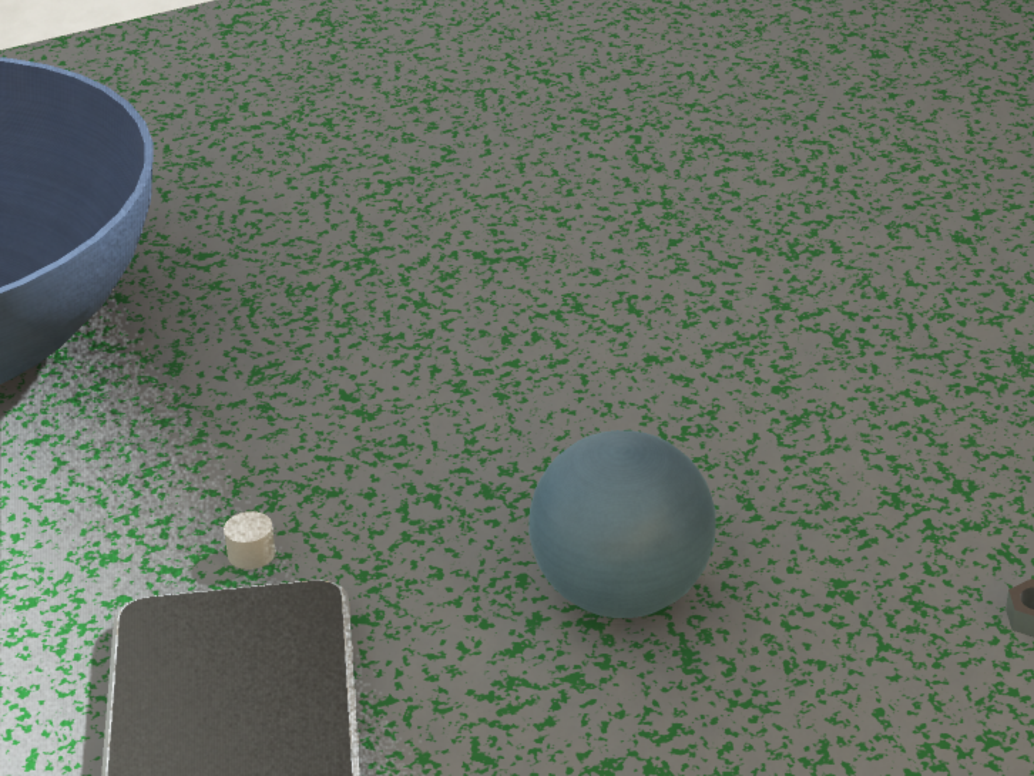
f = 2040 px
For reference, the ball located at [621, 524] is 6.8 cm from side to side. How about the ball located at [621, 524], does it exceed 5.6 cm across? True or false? True.
